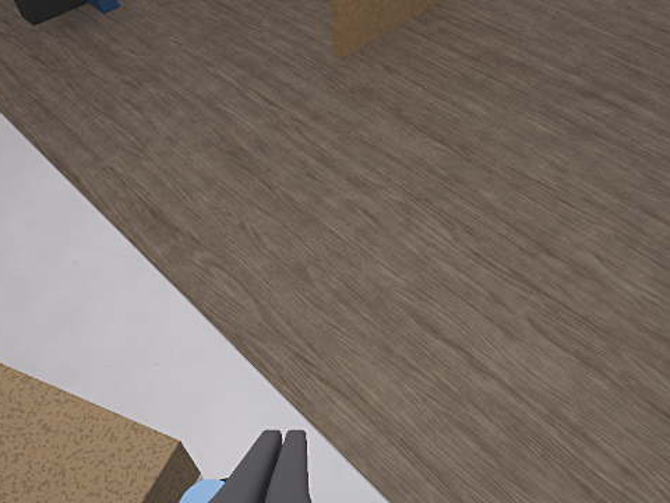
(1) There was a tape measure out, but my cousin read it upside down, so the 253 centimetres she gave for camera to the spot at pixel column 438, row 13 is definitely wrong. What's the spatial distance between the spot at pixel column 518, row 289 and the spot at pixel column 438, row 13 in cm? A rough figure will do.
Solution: 127
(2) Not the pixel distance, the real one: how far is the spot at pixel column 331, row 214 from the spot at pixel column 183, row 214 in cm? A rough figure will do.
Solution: 40
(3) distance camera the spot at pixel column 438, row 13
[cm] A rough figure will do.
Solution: 227
